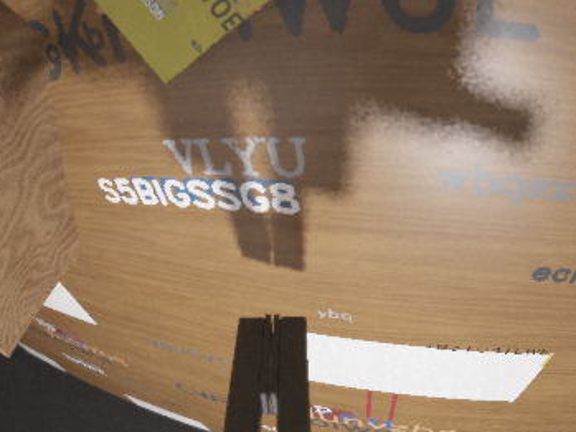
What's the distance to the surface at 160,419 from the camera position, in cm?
55.1 centimeters
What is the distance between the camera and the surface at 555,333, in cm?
14.4 centimeters
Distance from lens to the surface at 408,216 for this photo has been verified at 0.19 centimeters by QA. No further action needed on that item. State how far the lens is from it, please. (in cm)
Roughly 12.4 centimeters. The 0.19 centimeters figure must have the wrong number or unit.
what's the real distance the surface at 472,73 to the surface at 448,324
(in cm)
11.8 centimeters
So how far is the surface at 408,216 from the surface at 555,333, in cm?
10.6 centimeters
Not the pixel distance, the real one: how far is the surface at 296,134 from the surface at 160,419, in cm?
61.3 centimeters
